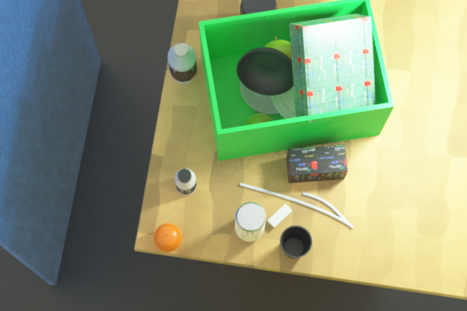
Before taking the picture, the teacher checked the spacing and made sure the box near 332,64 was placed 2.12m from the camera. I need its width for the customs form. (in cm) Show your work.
Distance from the camera ≈ 212.0 cm (as stated)
Opposite edges: (292, 67), (373, 62)
Apparent size = √((373 - 292)² + (67 - 62)²) = 81 px
Focal length ≈ 990 px
Actual size = distance from the camera · apparent size / focal length = 212.0 · 81 / 990 = 17.3 cm
